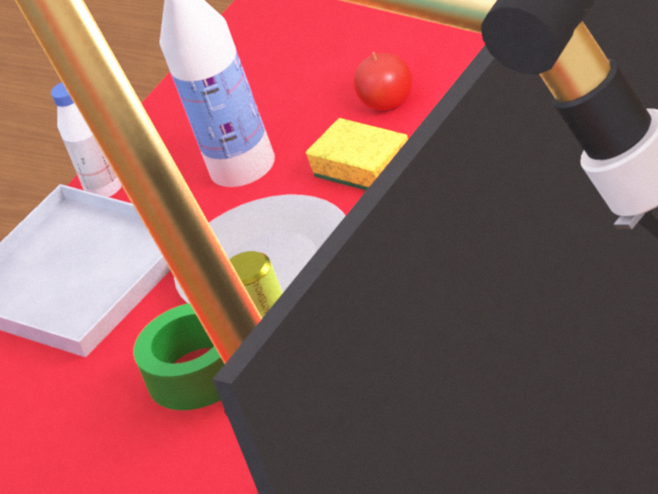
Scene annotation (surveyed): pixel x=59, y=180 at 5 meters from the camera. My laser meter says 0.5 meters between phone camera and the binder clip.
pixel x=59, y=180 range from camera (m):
5
